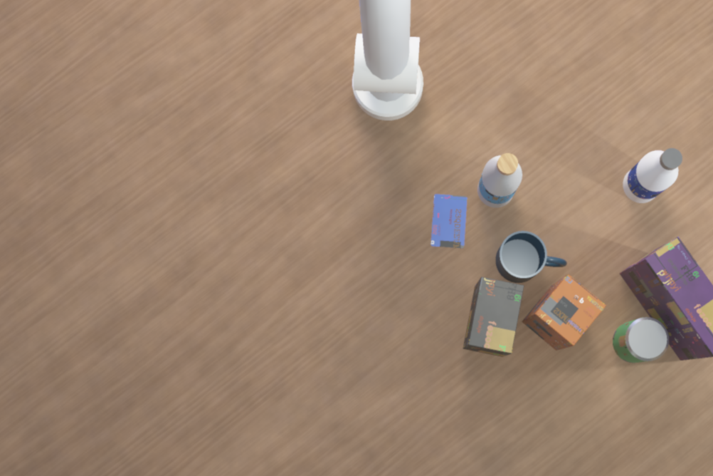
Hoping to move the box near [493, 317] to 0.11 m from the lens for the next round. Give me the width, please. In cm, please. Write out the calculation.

Depth ≈ 178.0 cm
Opposite edges: (469, 312), (517, 321)
Span in pixels = √((517 - 469)² + (321 - 312)²) = 49 px
Focal length ≈ 1210 px
Actual span = depth · span in pixels / focal length = 178.0 · 49 / 1210 = 7.2 cm
